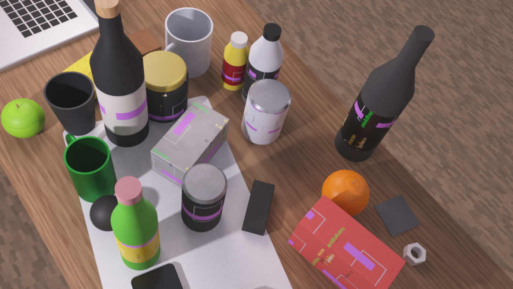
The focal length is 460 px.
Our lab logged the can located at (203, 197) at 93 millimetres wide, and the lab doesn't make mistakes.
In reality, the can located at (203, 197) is 93 millimetres wide.
